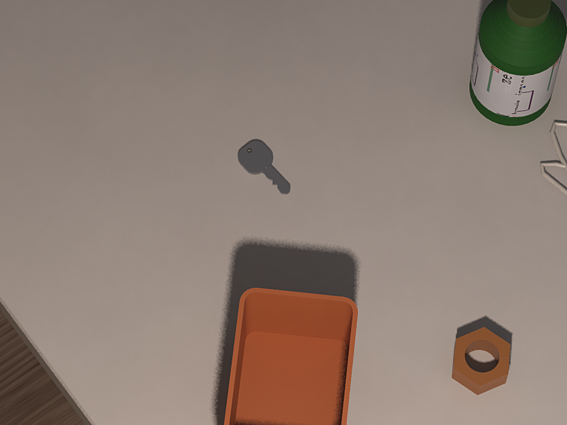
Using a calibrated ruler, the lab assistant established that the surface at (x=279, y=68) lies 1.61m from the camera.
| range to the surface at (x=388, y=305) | 1.54m |
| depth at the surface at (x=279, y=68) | 1.61m |
